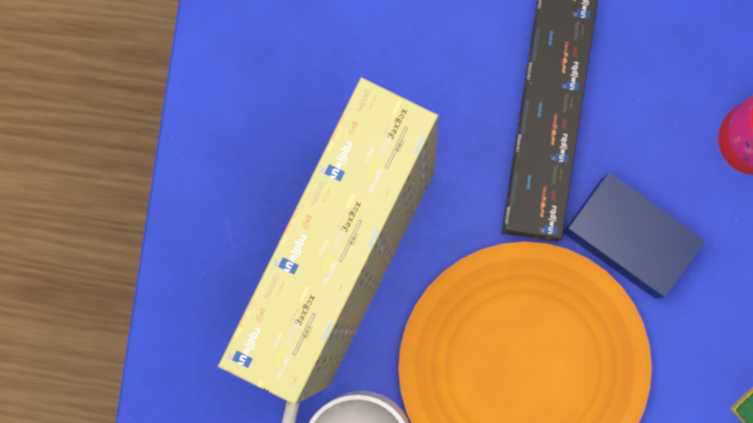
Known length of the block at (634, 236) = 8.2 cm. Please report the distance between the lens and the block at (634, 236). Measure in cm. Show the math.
True span = 8.2 cm (your figure)
Opposite edges: (585, 202), (683, 271)
Apparent span = √((683 − 585)² + (271 − 202)²) = 120 px
Focal length ≈ 1410 px
Depth = focal length × true span / apparent span = 1410 × 8.2 / 120 = 96.3 cm
